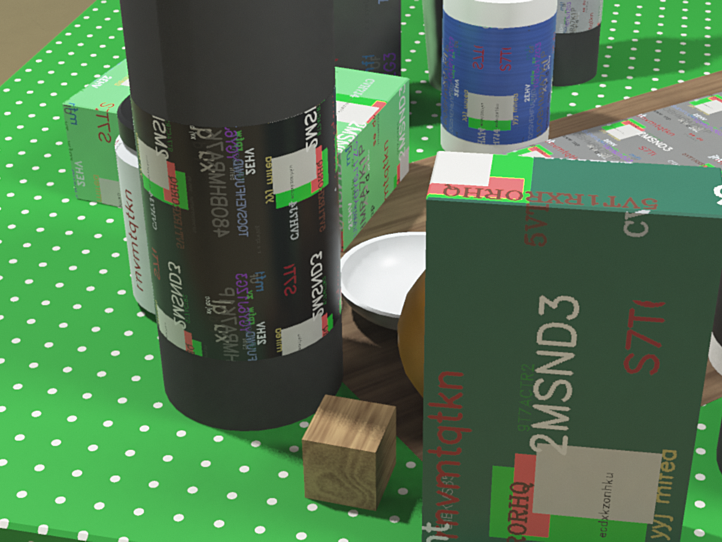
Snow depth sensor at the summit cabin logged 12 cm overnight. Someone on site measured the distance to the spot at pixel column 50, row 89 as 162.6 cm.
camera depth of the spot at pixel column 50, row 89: 162.6 cm
